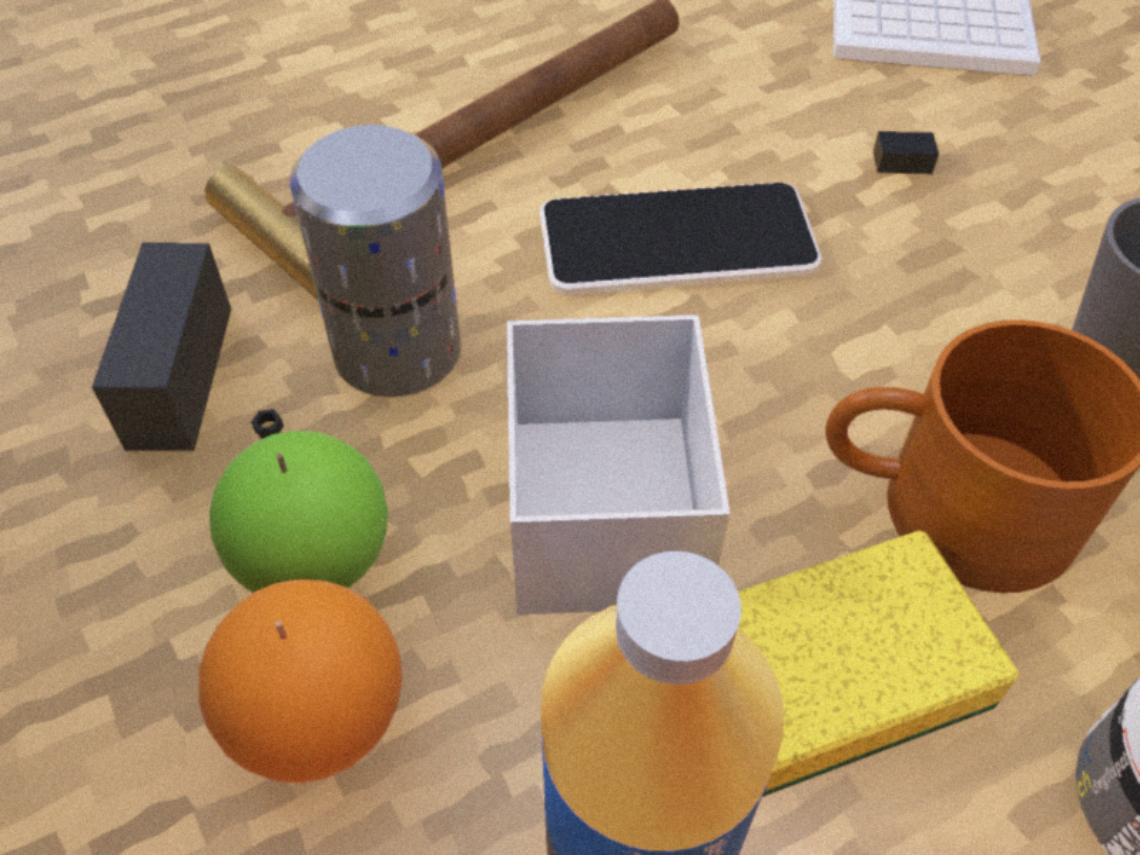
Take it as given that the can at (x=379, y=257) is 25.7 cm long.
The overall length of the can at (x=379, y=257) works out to 25.7 cm.
